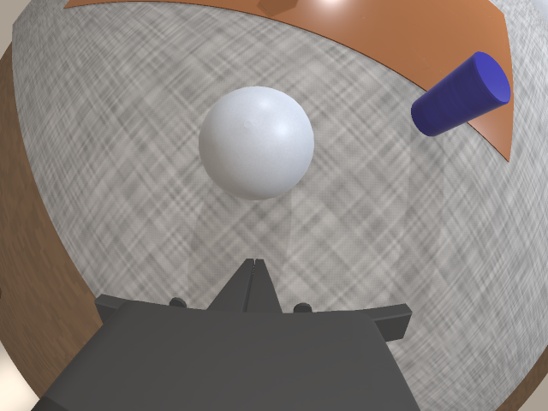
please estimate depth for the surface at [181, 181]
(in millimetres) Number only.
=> 168
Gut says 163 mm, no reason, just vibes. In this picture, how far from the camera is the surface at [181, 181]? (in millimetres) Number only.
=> 168
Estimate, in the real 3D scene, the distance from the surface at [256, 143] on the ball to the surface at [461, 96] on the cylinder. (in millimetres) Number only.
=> 127
